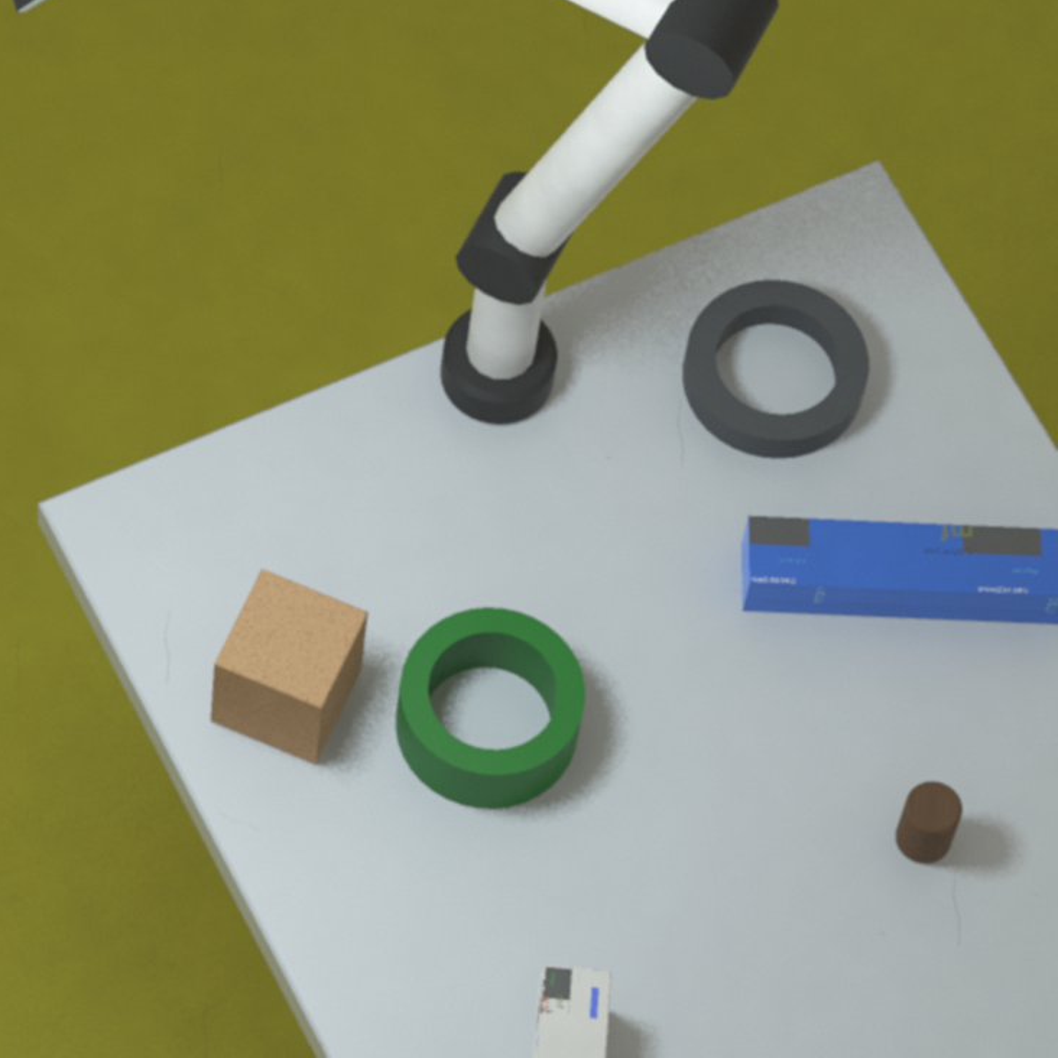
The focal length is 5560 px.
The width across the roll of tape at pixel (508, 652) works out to 0.11 metres.
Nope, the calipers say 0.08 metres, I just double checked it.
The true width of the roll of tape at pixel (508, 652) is 0.08 metres.
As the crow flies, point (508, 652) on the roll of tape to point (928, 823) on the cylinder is 0.2 metres.
